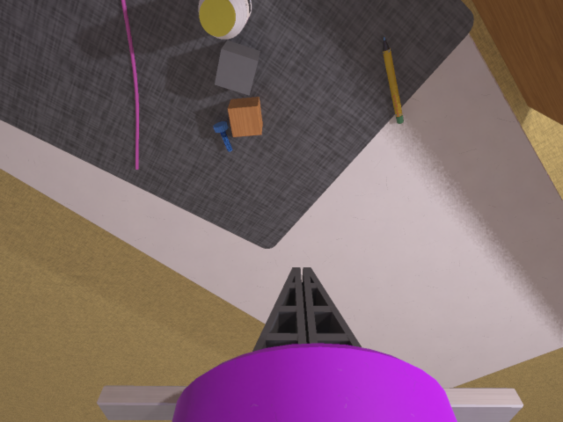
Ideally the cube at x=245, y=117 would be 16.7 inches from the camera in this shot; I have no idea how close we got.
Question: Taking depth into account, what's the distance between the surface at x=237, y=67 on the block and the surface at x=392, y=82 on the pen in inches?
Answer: ~7.8 inches

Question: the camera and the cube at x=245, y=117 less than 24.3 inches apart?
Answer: yes

